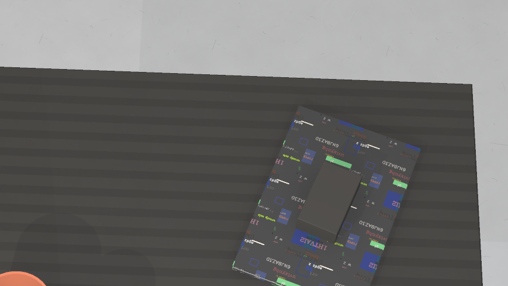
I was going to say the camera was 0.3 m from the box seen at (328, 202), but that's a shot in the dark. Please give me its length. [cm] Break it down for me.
Distance ≈ 185.2 cm
Edges: (313, 235), (343, 168)
Size in pixels = √((343 - 313)² + (235 - 168)²) = 73 px
Focal length ≈ 1580 px
Physical size = distance · size in pixels / focal length = 185.2 · 73 / 1580 = 8.6 cm
